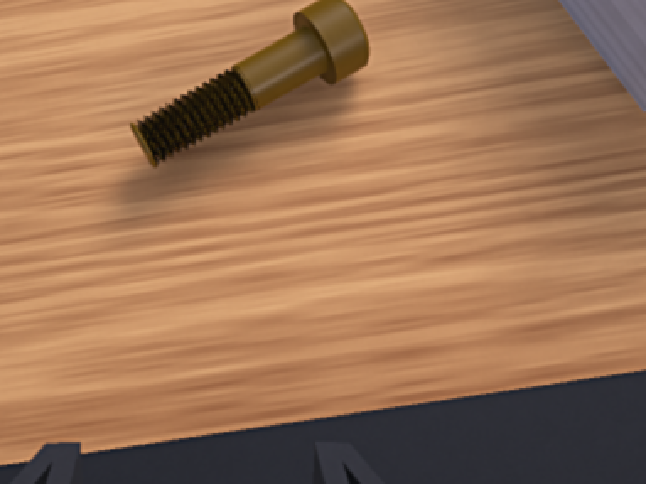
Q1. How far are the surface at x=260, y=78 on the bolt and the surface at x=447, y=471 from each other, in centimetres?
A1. 7.7 centimeters

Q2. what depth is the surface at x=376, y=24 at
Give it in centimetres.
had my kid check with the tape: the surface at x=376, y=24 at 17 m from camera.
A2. About 17.3 centimeters, going by the photo. Is 17 m a typo?

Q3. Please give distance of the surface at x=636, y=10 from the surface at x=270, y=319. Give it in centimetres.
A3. 8.4 centimeters

